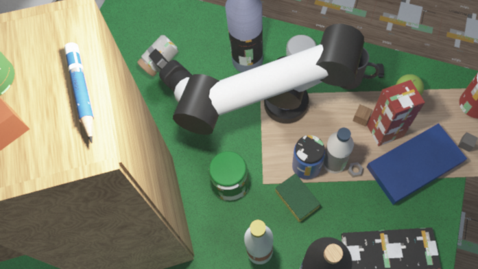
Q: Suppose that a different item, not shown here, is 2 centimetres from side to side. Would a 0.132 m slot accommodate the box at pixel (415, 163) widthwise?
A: Yep
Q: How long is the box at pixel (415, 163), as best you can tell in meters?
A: ~0.227 m
